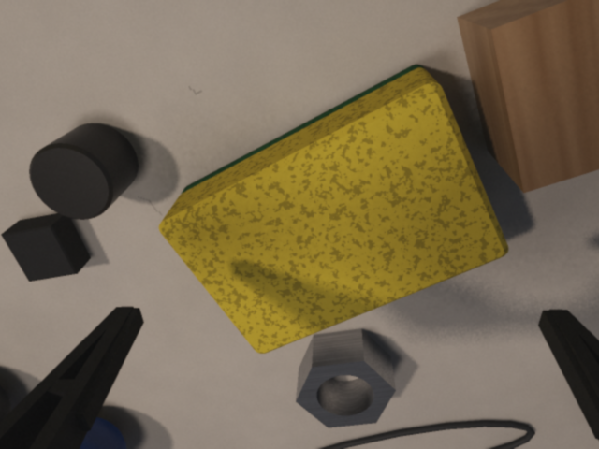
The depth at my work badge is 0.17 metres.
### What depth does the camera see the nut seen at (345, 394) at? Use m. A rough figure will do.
0.22 metres.

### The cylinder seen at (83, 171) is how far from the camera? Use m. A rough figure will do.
0.16 metres.

